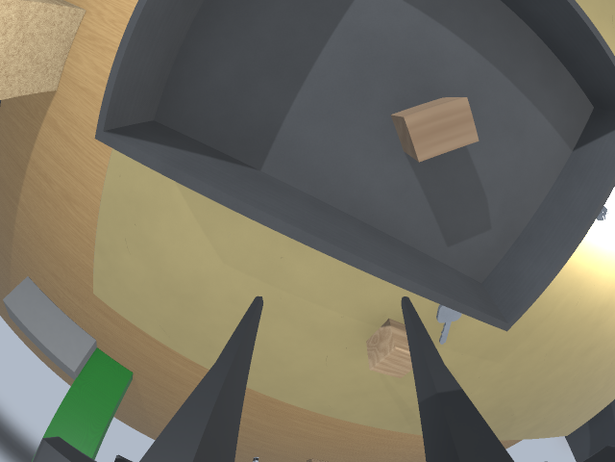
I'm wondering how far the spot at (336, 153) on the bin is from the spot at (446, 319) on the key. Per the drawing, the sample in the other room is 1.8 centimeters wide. Approx. 16.3 centimeters
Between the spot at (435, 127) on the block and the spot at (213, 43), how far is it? Approx. 13.3 centimeters
